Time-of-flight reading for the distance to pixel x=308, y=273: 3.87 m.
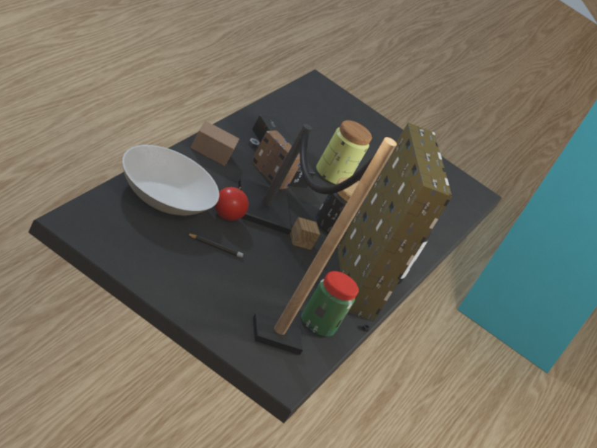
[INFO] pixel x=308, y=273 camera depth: 3.87 m
